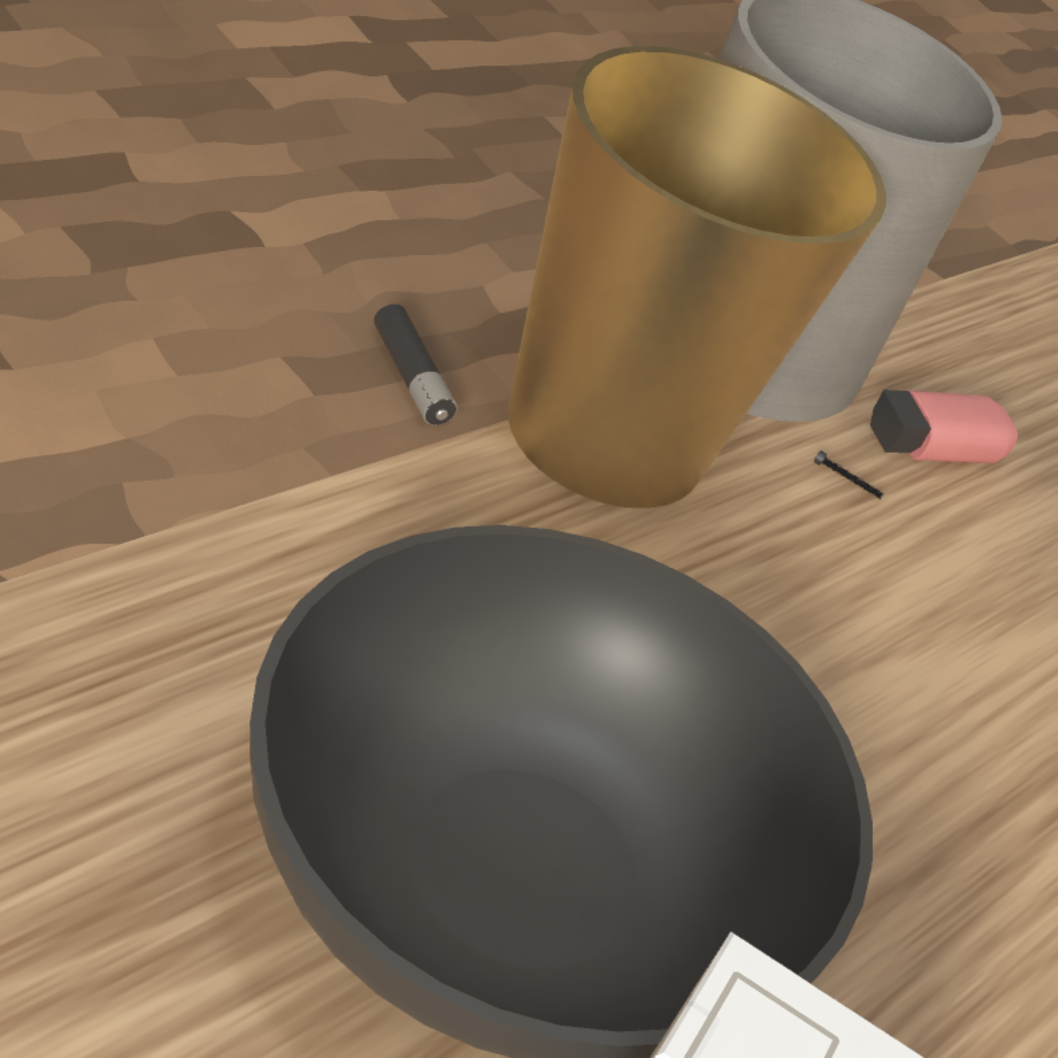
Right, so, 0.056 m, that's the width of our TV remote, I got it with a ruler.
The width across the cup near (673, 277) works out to 0.078 m.
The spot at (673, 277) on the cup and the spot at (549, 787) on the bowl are 0.134 m apart.
